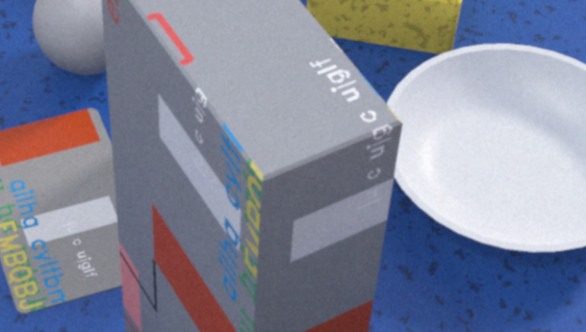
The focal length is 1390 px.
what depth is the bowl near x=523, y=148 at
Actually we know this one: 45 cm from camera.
45 cm
